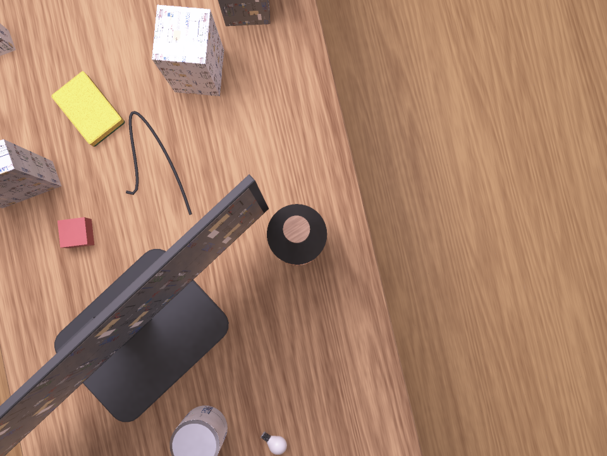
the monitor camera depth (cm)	79
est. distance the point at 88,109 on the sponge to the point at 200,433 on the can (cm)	49
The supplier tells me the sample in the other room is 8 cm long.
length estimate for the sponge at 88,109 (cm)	10
